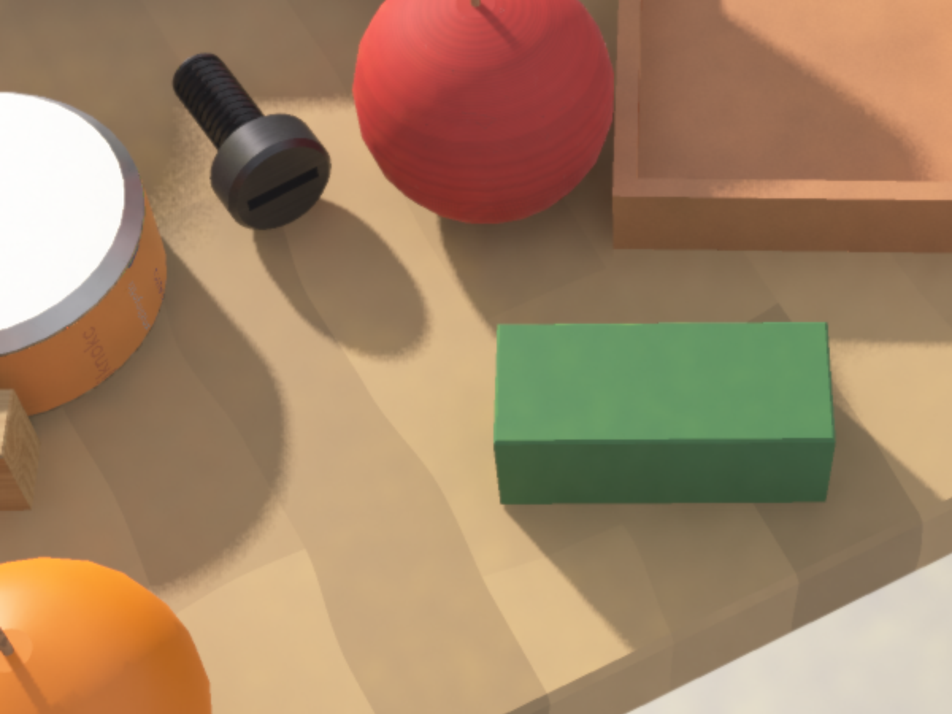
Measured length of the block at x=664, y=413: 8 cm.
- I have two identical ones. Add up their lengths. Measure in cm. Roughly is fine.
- 16 cm
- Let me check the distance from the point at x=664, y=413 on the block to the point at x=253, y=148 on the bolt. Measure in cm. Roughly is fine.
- ~13 cm
